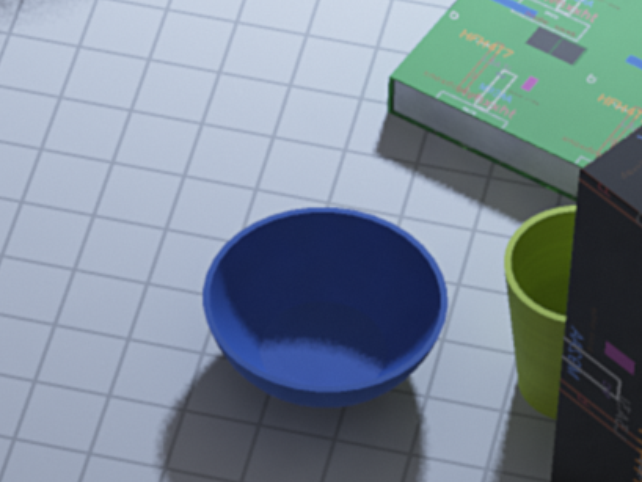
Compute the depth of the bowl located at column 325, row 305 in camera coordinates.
7.3 feet
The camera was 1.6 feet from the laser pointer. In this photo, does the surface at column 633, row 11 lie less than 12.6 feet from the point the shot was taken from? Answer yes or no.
Yes
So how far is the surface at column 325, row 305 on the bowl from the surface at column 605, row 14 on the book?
0.7 feet
